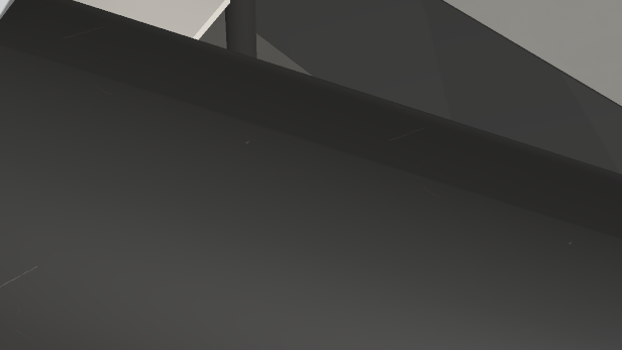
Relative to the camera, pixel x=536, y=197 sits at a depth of 61.1 cm.
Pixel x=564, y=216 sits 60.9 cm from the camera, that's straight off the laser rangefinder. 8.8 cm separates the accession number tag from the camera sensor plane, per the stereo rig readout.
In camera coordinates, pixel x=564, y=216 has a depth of 60.9 cm.
